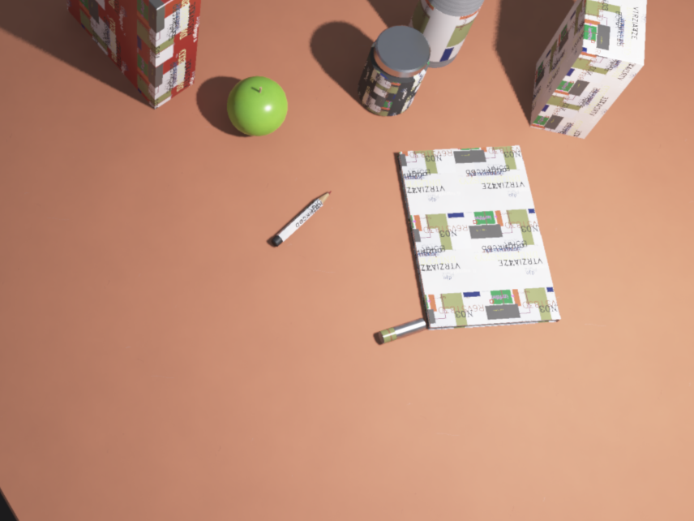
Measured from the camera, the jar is 1186 millimetres away.
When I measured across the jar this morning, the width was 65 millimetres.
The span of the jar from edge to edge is 65 millimetres.
